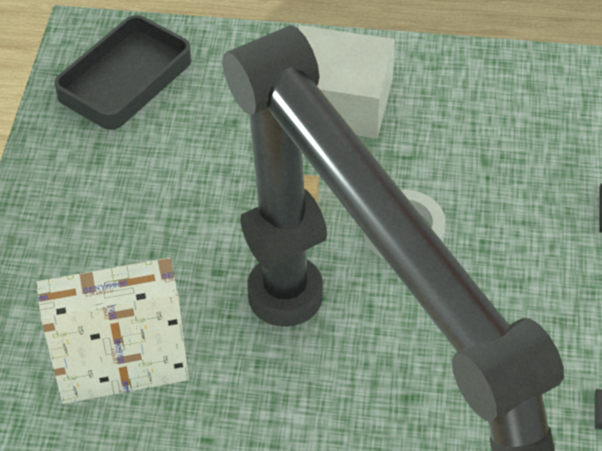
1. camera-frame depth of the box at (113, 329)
1.66 metres
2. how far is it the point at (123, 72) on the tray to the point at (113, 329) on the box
0.58 metres
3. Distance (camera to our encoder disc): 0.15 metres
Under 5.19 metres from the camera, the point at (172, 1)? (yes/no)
yes
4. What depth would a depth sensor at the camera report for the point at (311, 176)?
1.94 metres
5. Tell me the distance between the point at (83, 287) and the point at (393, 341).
0.41 metres
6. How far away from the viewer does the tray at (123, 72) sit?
2.12 metres
